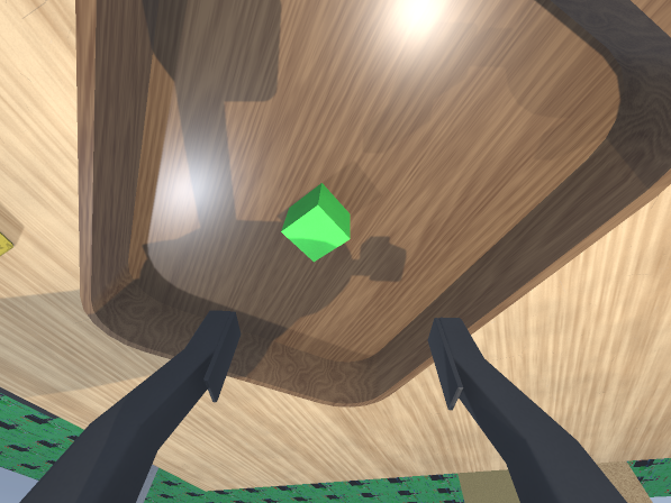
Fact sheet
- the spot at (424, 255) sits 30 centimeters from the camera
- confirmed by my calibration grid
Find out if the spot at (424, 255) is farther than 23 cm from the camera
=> Yep
